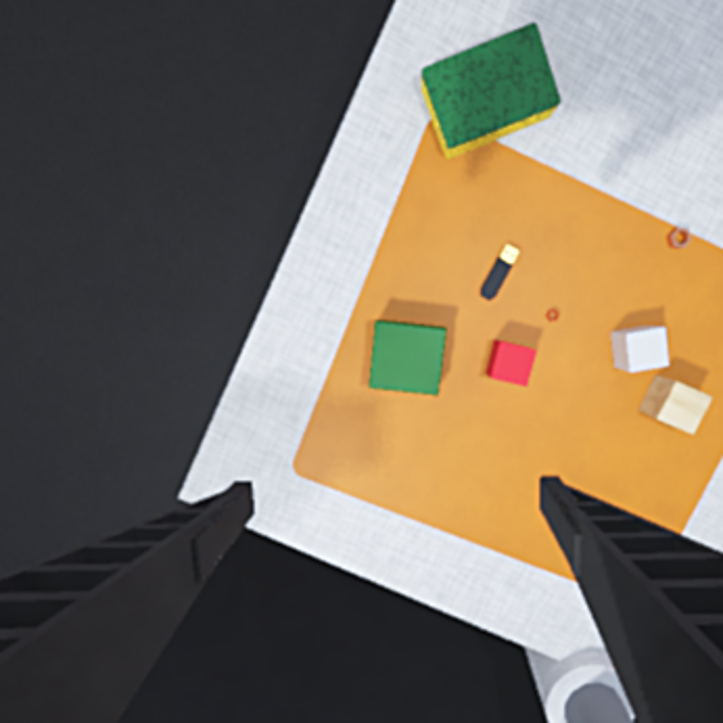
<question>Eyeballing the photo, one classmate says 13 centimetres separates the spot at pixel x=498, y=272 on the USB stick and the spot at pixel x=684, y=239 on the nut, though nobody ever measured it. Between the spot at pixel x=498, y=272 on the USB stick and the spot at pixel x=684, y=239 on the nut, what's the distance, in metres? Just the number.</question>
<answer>0.165</answer>
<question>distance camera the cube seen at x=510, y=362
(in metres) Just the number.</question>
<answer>0.357</answer>
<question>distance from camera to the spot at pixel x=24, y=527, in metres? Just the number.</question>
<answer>1.373</answer>
